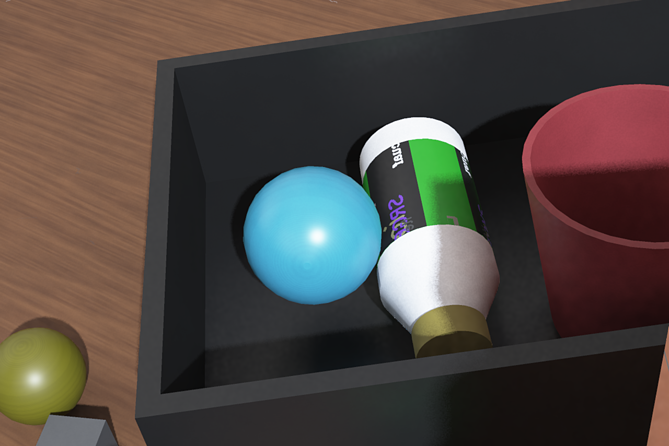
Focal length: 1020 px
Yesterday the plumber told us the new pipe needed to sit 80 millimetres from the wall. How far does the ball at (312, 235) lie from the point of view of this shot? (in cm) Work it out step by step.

Real span ≈ 5.5 cm
Edge pixels: (243, 235), (381, 235)
Apparent span = 381 - 243 = 138 px
Depth = focal length × real span / apparent span = 1020 × 5.5 / 138 = 40.7 cm
